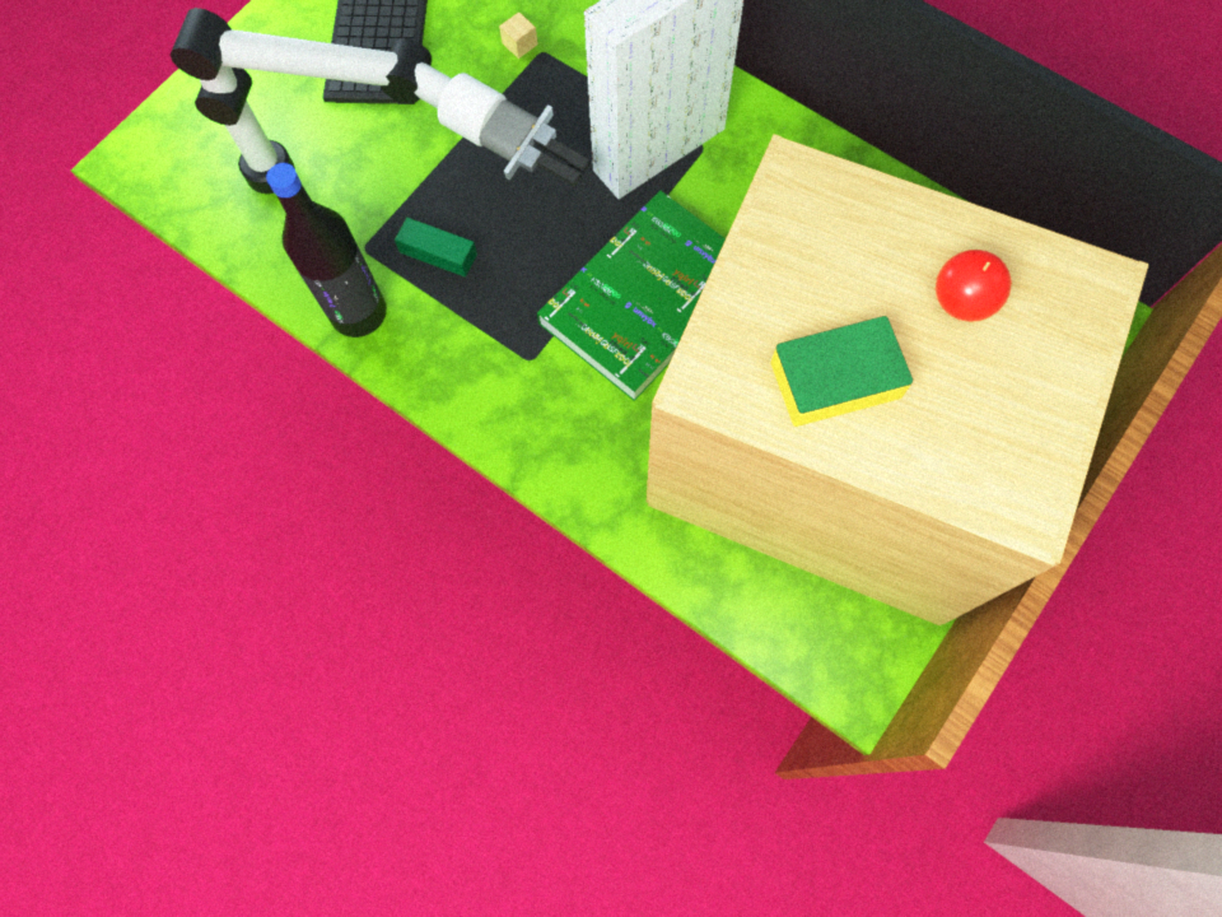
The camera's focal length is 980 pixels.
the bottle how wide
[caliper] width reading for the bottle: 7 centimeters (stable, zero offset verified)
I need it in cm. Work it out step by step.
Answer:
True size = 7.0 cm (from the question)
No estimate is needed, so the answer is 7.0 cm.
